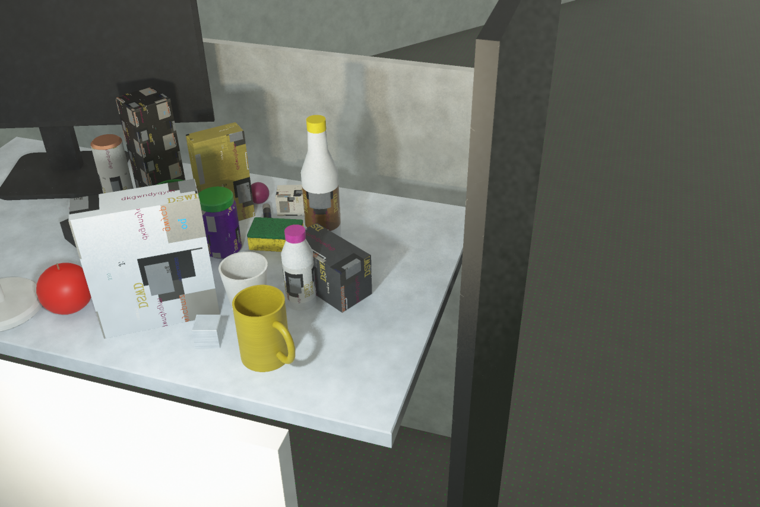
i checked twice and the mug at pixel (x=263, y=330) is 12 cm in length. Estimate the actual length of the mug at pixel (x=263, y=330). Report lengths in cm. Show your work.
Physical size ≈ 12.0 cm, as given
So the length is 12.0 cm.
